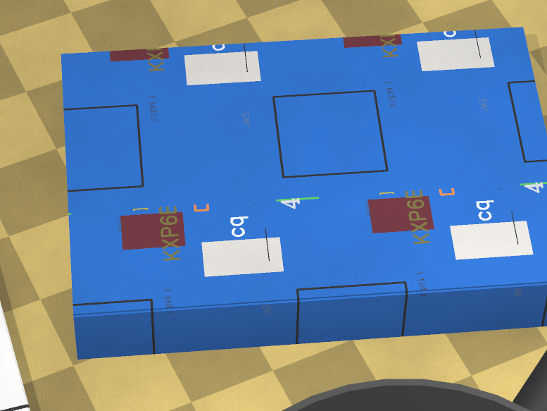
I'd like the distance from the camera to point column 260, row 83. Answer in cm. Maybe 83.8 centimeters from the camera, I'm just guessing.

Roughly 103.6 cm

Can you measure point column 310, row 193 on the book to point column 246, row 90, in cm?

Roughly 6.7 cm

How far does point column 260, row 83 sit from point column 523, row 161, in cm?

Roughly 12.8 cm

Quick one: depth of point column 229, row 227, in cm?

Roughly 98.4 cm

